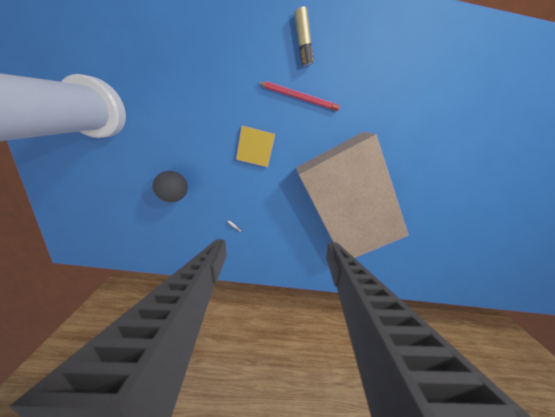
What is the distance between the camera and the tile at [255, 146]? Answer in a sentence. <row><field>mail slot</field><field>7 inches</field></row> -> Relative to the camera, the tile at [255, 146] sits at a depth of 14 inches.
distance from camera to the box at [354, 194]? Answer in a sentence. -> The box at [354, 194] has a depth from the camera of 14 inches.
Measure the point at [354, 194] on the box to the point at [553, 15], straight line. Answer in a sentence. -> The direct distance between the point at [354, 194] on the box and the point at [553, 15] works out to 60 inches.
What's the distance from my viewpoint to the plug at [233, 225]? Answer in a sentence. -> The distance from the camera to the plug at [233, 225] is 17 inches.
